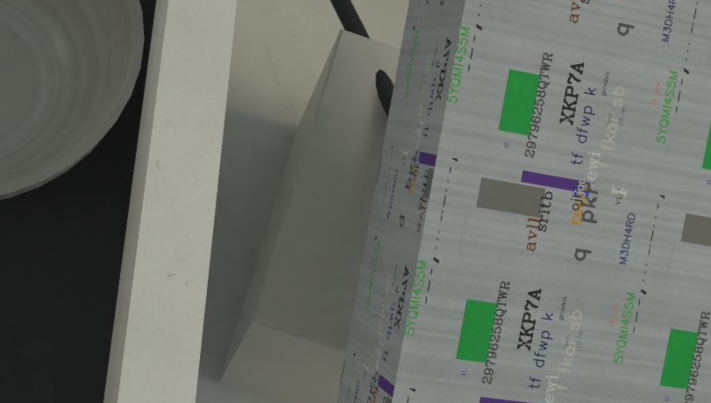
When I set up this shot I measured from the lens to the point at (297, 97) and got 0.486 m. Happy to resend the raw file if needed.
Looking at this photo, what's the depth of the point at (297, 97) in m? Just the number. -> 0.486
